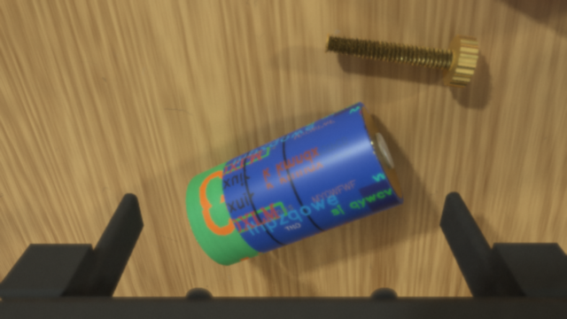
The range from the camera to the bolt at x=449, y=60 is 12cm.
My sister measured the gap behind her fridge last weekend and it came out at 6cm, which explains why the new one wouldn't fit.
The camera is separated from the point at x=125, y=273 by 19cm.
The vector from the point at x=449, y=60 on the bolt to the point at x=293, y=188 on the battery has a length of 6cm.
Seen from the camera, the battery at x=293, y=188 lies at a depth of 12cm.
